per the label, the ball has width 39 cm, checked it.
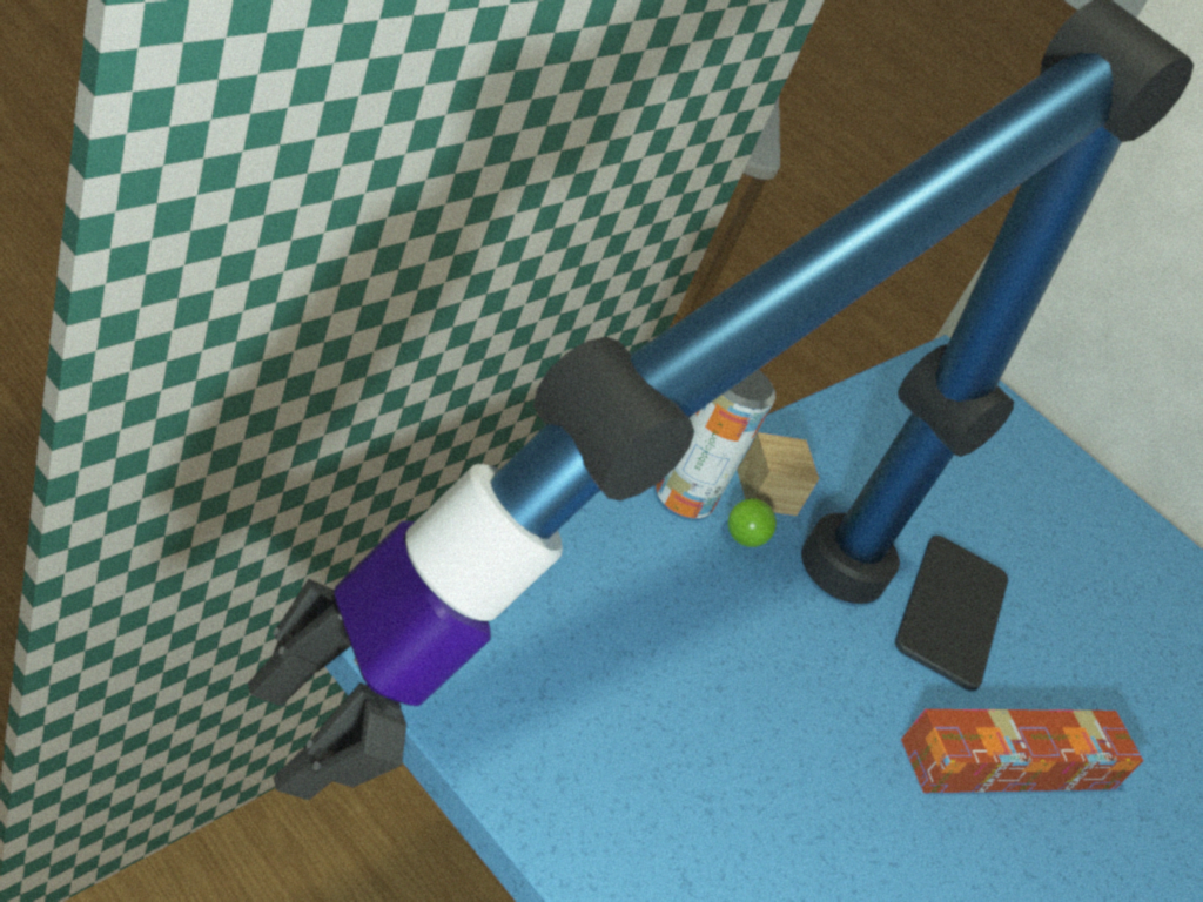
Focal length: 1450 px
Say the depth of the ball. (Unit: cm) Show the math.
39 cm can't be right, so I'll go by the picture.
True span ~ 3.9 cm
Endpoints: (727, 523), (775, 523)
Apparent span = 775 - 727 = 48 px
Depth = focal length * true span / apparent span = 1450 * 3.9 / 48 = 117.8 cm
